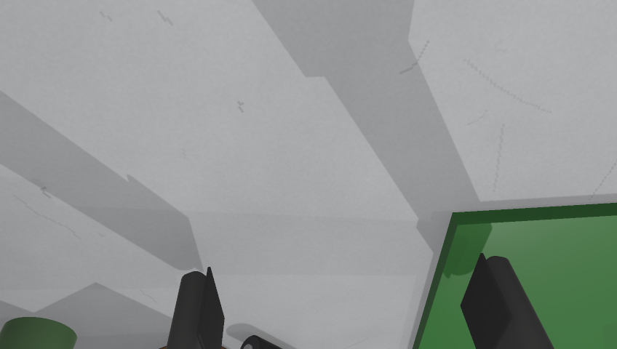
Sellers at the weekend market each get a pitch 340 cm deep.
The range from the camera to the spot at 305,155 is 9.1 cm.
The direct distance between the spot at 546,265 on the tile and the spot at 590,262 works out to 1.2 cm.
